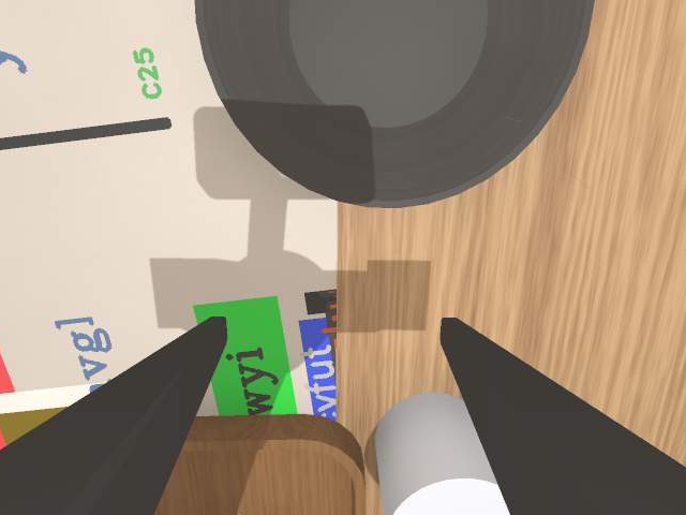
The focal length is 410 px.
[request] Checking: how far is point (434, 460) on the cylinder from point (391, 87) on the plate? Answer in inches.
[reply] 6in.
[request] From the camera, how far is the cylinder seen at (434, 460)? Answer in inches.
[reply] 7in.
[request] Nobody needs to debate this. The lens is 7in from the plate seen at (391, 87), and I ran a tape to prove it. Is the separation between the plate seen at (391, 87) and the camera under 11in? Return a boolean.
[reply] True
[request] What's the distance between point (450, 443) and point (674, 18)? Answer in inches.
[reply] 8in.
